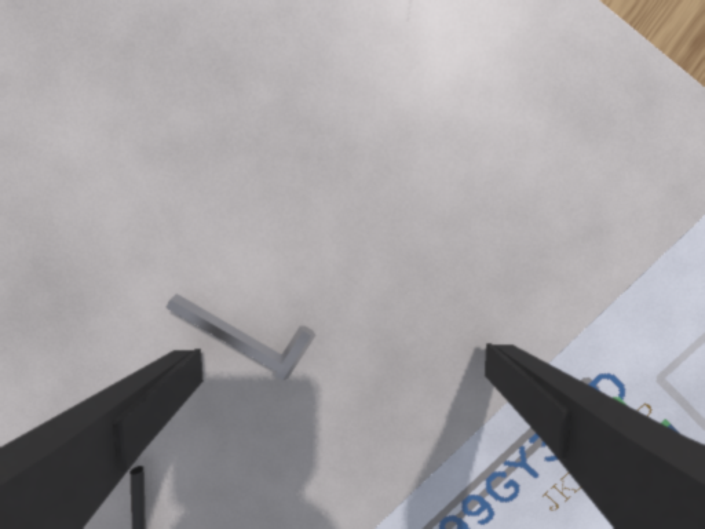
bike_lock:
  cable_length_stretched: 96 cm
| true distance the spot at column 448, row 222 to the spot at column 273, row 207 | 6 cm |
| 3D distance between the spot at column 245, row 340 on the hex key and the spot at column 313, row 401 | 3 cm |
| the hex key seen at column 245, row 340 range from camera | 11 cm |
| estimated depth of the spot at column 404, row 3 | 11 cm |
